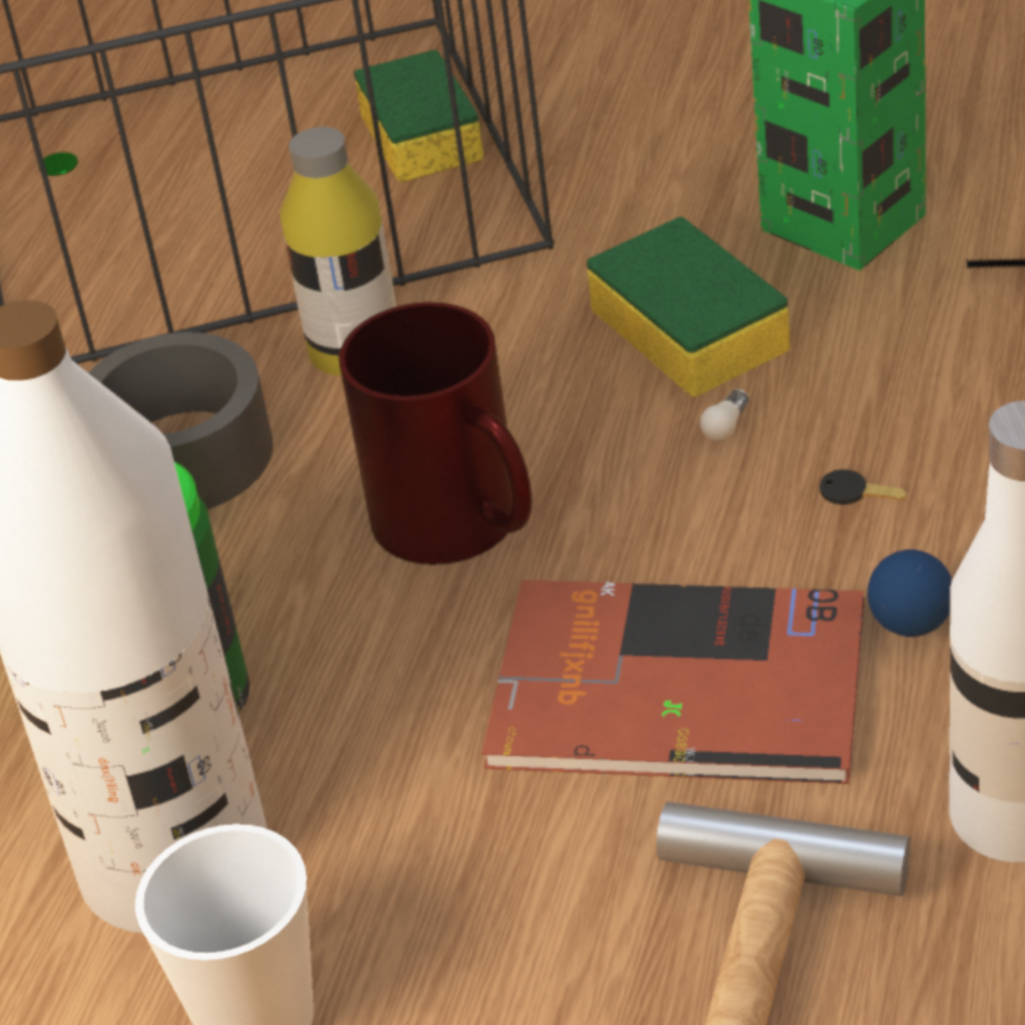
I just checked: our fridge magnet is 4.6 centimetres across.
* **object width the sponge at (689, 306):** 7.7 centimetres.
